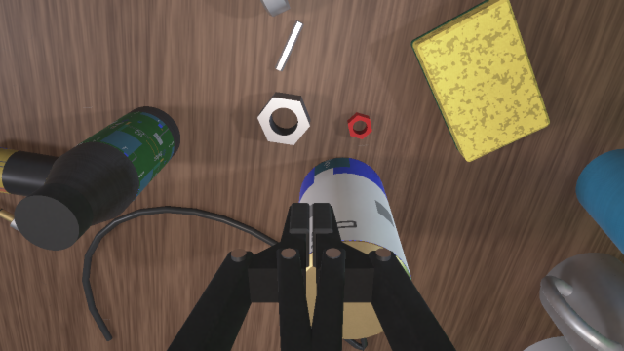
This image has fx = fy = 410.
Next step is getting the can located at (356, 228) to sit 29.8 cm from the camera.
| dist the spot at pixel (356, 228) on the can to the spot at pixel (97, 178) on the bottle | 13.7 cm |
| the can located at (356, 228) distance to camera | 21.9 cm |
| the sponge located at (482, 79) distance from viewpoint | 26.4 cm |
